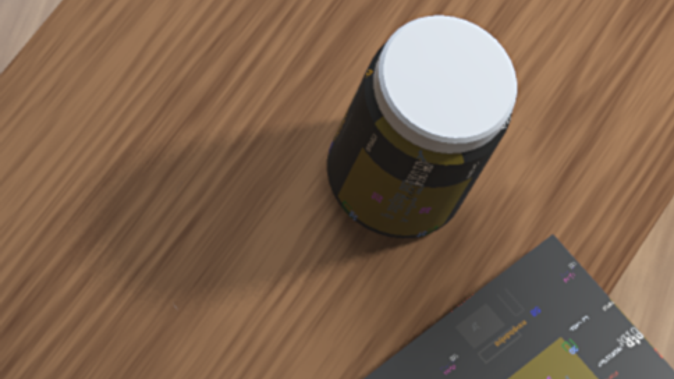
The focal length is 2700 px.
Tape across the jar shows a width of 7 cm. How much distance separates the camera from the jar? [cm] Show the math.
True size ≈ 7.0 cm (your figure)
Edge pixels: (355, 94), (487, 160)
Size in pixels = √((487 − 355)² + (160 − 94)²) = 148 px
Depth = focal length × true size ÷ size in pixels = 2700 × 7.0 ÷ 148 = 127.7 cm
